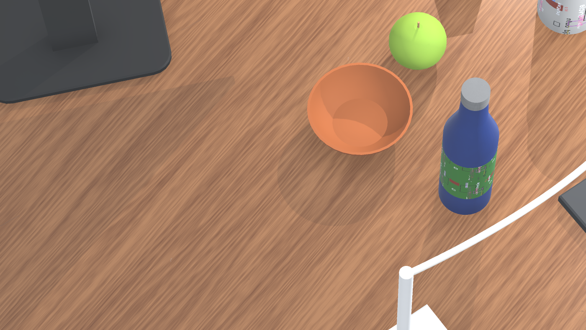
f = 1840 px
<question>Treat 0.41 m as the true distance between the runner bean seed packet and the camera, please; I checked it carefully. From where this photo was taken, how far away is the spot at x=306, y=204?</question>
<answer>2.09 m.</answer>
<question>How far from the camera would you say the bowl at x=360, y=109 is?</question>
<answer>2.14 m.</answer>
